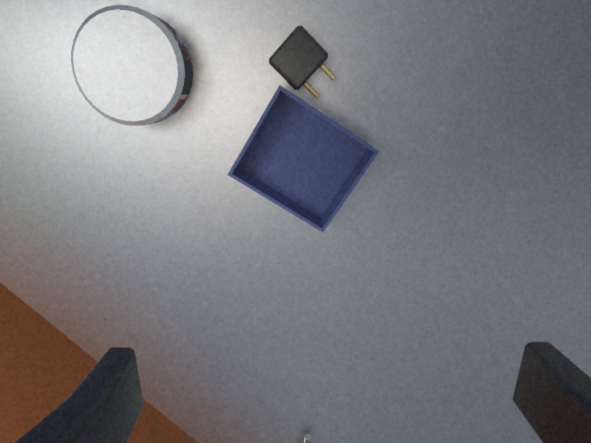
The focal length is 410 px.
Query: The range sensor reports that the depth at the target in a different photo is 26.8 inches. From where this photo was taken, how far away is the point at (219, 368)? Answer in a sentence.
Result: The distance from the camera to the point at (219, 368) is 16.8 inches.
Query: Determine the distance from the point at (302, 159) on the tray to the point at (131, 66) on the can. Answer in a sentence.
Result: Going straight from the point at (302, 159) on the tray to the point at (131, 66) on the can covers 6 inches.
